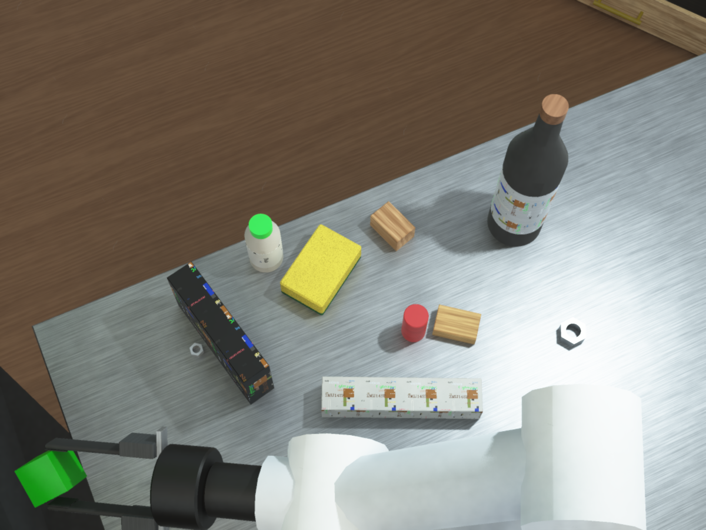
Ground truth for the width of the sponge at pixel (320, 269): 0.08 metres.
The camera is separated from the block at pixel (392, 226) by 1.54 metres.
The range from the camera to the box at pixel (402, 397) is 1.43 metres.
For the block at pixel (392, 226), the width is 0.05 metres.
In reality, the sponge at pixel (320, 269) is 0.08 metres wide.
